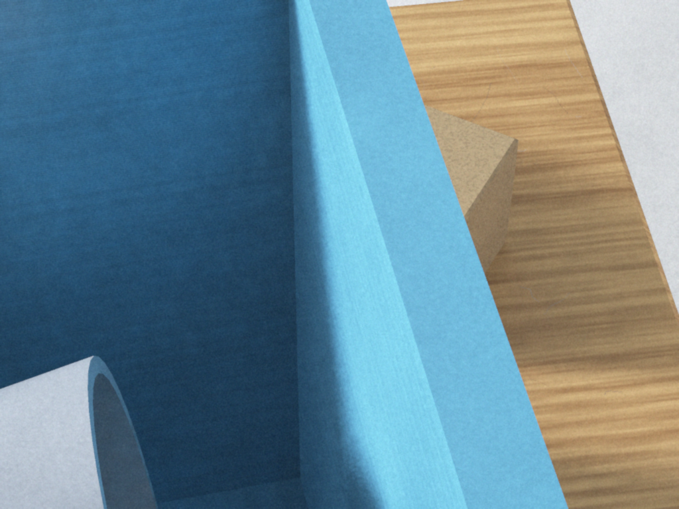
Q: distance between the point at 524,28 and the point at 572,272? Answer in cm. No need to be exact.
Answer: 10 cm
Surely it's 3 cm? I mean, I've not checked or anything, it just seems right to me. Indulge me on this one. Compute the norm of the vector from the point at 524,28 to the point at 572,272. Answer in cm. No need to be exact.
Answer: 10 cm
